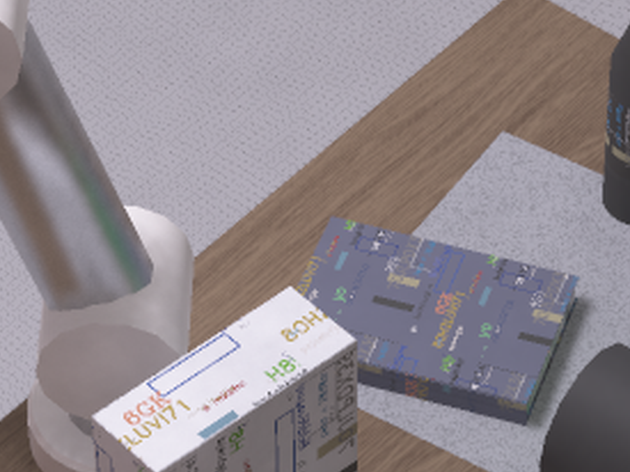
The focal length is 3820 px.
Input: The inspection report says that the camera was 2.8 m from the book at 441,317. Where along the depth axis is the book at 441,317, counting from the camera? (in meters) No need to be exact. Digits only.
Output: 2.8
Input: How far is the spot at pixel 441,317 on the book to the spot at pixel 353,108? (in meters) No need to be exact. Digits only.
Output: 1.2
